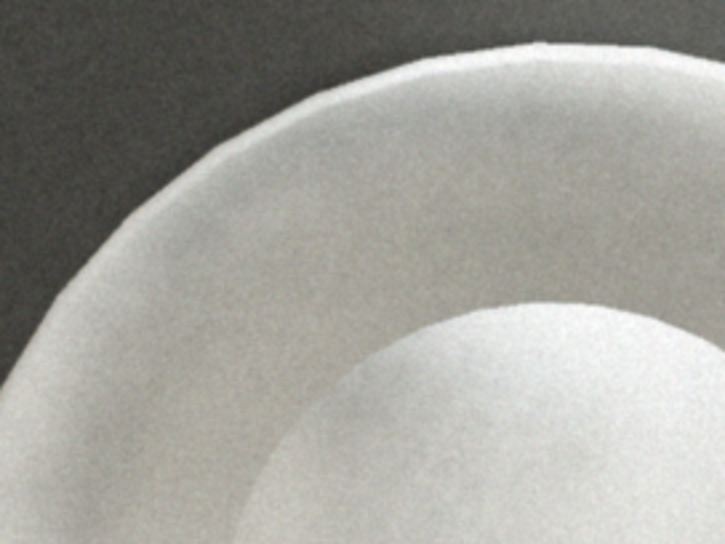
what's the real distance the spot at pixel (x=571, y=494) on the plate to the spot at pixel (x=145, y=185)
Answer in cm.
10

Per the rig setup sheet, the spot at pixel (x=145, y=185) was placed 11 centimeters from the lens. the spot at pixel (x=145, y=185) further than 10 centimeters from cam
yes

